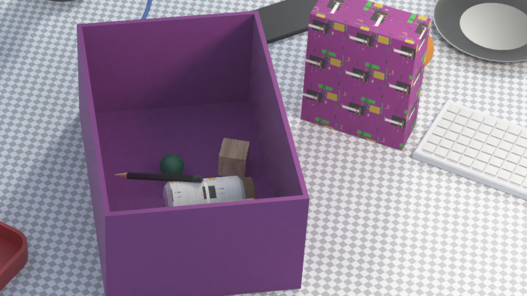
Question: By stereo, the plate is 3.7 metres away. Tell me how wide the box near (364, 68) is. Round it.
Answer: 0.2 metres

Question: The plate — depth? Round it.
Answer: 3.7 metres

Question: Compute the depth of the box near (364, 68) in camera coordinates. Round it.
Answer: 3.3 metres

